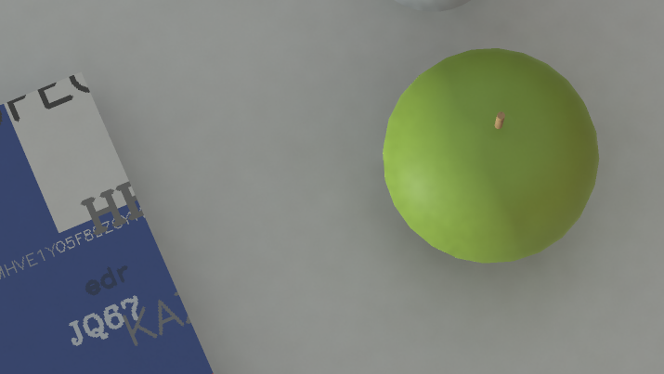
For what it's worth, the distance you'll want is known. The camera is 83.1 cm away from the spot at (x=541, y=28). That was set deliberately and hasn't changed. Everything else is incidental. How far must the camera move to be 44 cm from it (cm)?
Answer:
39.1 cm
